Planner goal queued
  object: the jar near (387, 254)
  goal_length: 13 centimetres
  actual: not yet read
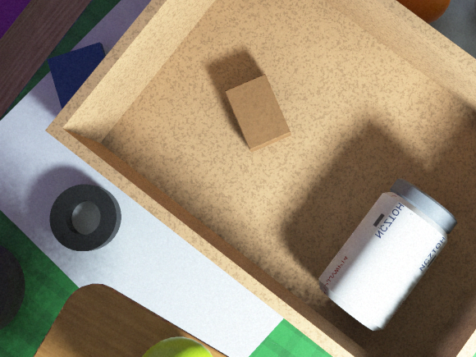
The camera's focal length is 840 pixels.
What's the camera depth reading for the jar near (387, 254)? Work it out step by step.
Actual span ≈ 12.0 cm
Endpoints: (346, 310), (431, 197)
Apparent span = √((431 - 346)² + (310 - 197)²) = 141 px
Depth = focal length × actual span / apparent span = 840 × 12.0 / 141 = 71.5 cm
